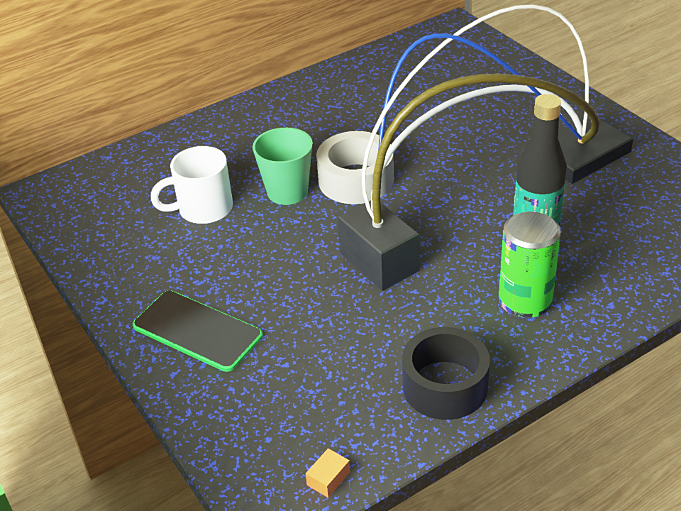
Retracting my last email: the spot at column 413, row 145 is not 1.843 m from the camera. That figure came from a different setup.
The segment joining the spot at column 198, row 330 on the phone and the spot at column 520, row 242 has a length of 0.406 m.
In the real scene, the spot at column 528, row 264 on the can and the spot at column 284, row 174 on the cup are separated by 0.381 m, point to point.
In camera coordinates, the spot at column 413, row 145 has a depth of 1.545 m.
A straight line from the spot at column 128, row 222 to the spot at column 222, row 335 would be 0.28 m long.
